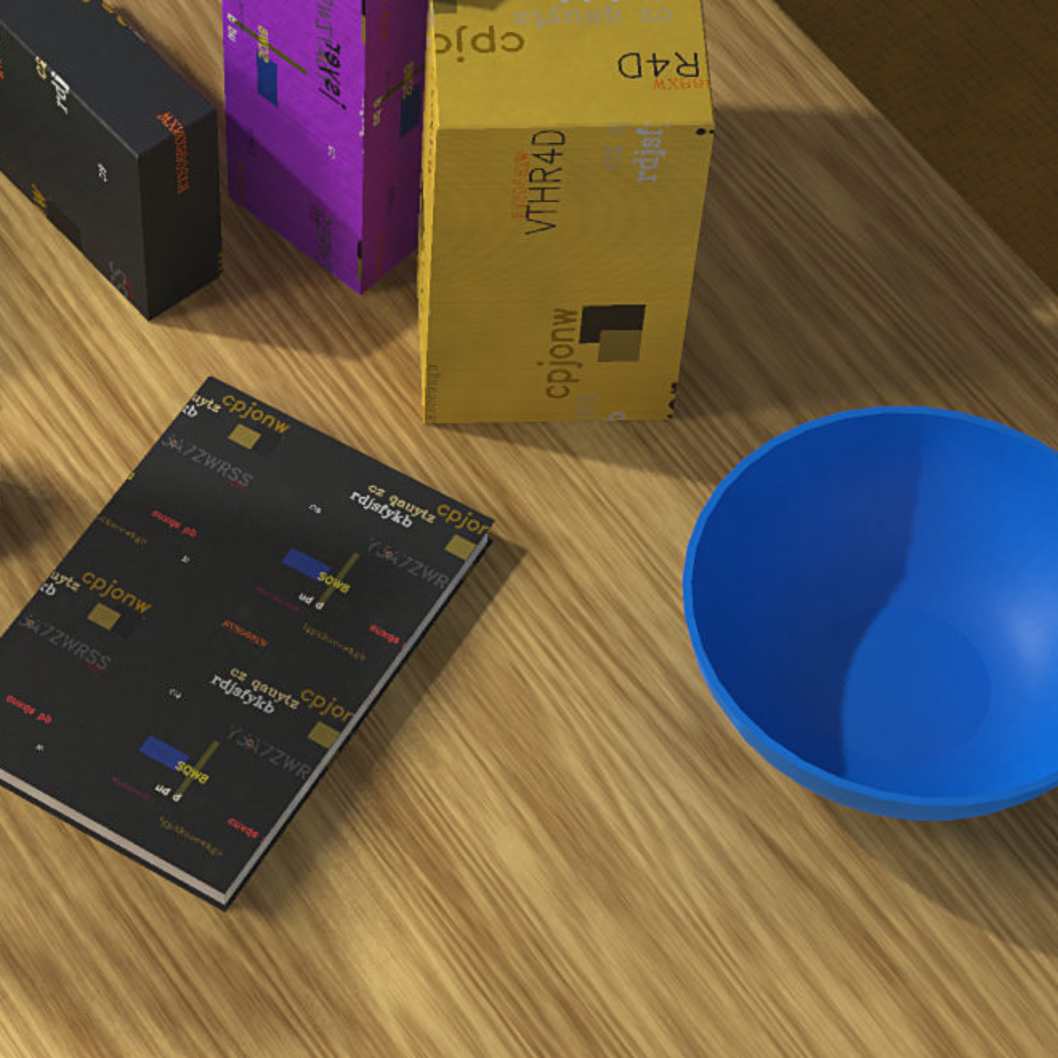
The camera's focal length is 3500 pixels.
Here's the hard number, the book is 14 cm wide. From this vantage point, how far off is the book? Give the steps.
Real size = 14.0 cm (your figure)
Edges: (81, 538), (354, 735)
Apparent size = √((354 - 81)² + (735 - 538)²) = 337 px
Depth = focal length × real size / apparent size = 3500 × 14.0 / 337 = 145.4 cm
